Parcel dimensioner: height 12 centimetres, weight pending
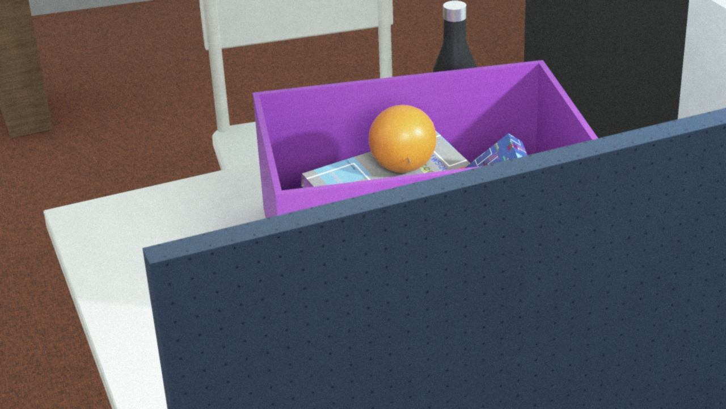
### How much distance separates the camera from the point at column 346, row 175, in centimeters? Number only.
157

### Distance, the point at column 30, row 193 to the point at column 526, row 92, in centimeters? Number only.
223

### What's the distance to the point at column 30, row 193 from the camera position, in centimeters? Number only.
359

